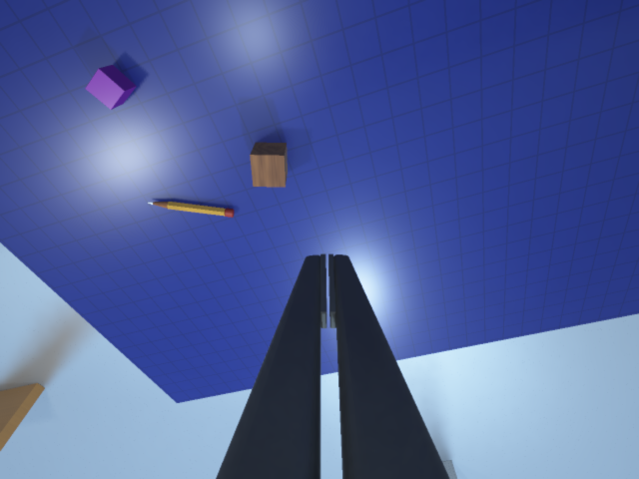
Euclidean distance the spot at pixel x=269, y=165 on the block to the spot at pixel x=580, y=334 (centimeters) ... 181.8
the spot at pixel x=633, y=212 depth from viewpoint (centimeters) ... 41
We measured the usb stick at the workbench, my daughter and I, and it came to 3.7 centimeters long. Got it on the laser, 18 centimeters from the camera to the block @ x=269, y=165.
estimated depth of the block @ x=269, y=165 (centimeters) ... 18
